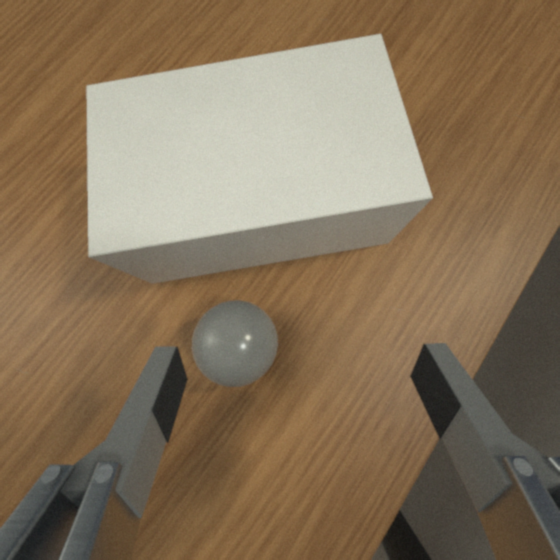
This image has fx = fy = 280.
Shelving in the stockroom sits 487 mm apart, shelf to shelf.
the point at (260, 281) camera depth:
265 mm
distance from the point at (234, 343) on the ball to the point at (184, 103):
180 mm
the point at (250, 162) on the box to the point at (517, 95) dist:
314 mm
